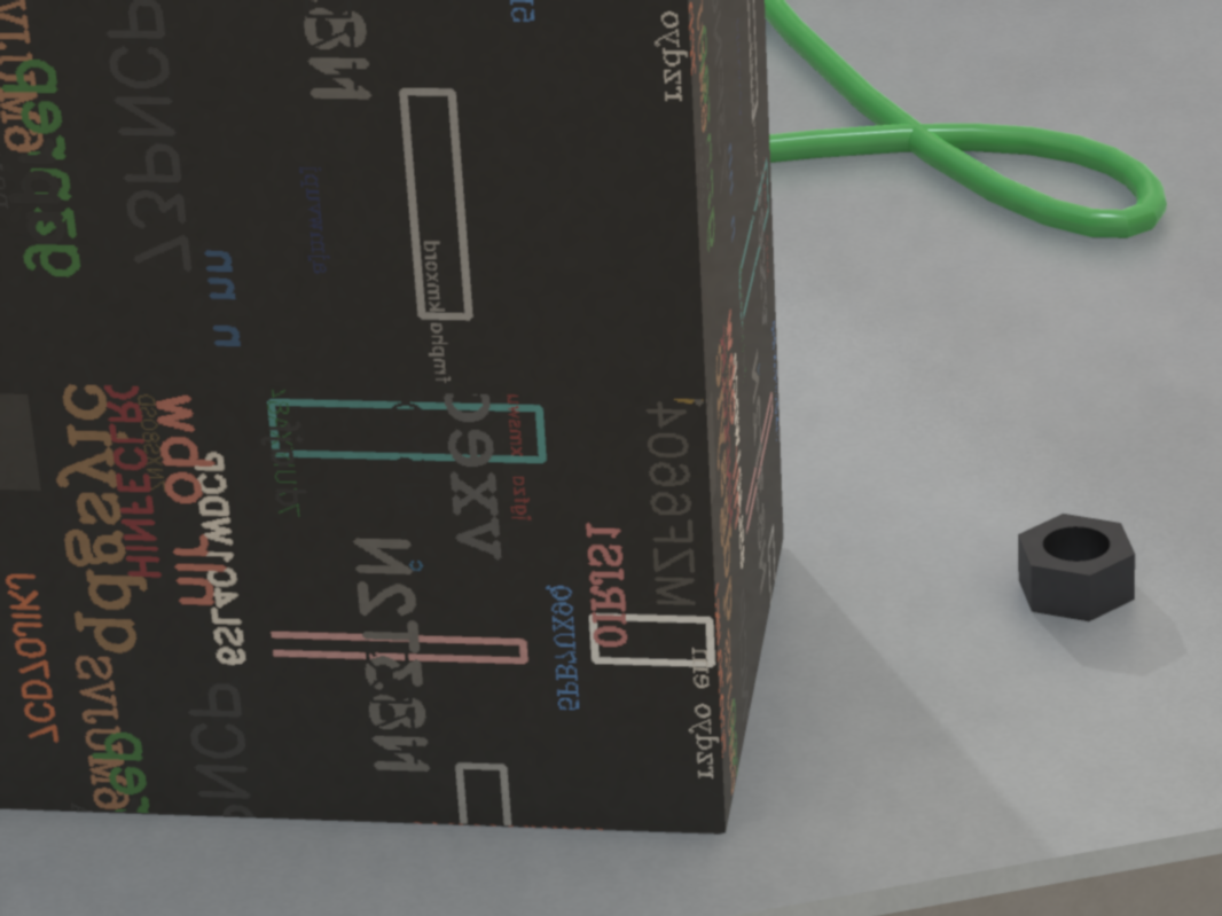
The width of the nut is 1.4 centimetres.
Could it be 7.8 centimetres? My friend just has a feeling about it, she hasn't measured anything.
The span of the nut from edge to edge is 1.4 centimetres.
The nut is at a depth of 50.8 centimetres.
